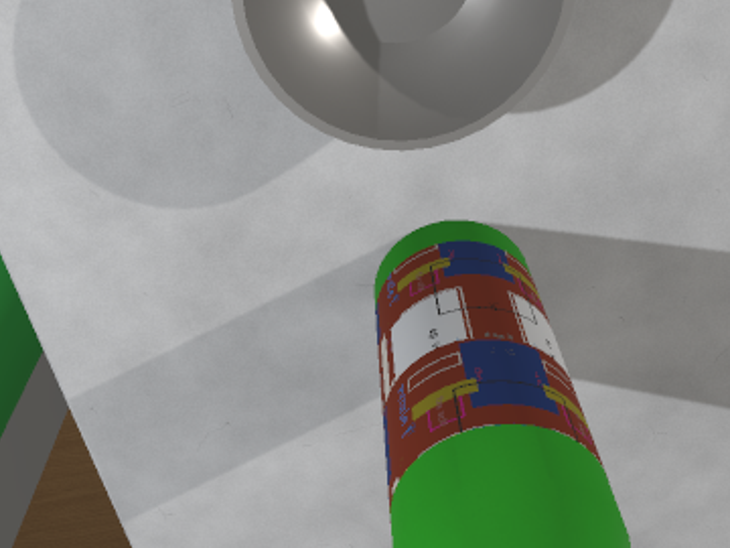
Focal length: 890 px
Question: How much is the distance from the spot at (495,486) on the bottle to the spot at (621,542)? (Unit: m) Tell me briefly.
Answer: Around 0.033 metres.

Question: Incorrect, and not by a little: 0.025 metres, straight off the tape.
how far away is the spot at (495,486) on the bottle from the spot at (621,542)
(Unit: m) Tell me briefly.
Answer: According to the information above, 0.025 metres.

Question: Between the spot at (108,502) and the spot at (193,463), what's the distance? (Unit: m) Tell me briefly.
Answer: Straight line: 0.996 metres.

